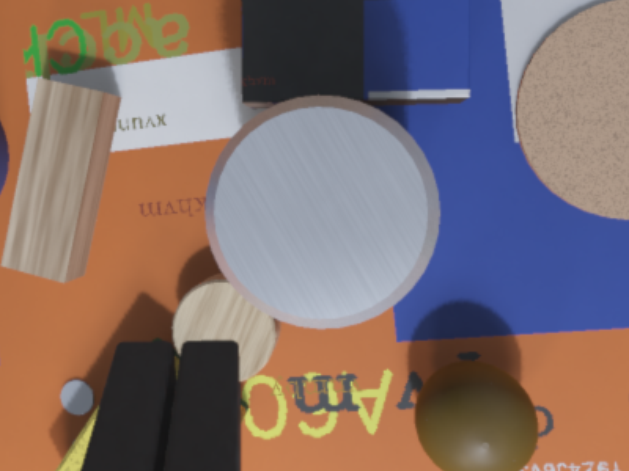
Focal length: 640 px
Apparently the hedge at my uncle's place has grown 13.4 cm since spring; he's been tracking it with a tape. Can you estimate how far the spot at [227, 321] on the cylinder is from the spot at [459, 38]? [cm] 16 cm
